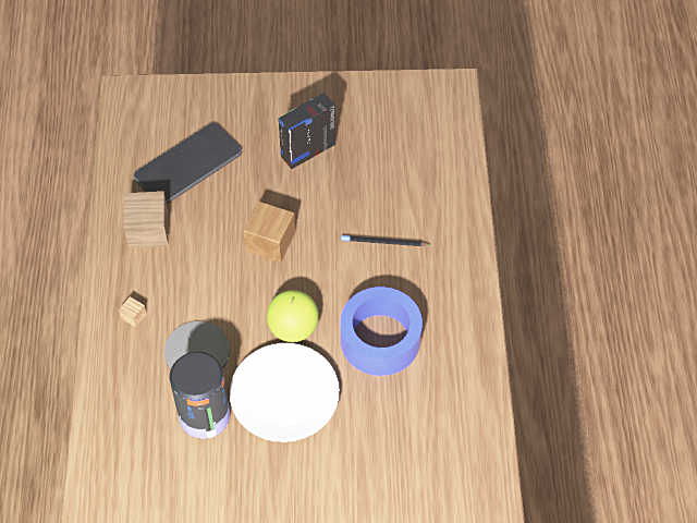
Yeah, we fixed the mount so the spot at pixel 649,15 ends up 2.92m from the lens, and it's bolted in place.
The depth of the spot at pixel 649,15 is 2.92m.
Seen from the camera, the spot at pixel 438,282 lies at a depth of 1.82m.
